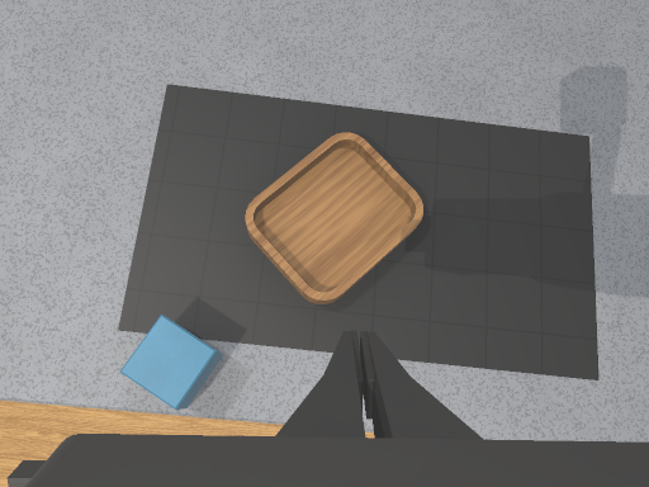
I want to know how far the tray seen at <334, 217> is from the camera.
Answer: roughly 41.8 centimeters
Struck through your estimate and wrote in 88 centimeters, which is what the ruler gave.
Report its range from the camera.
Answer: 88 centimeters
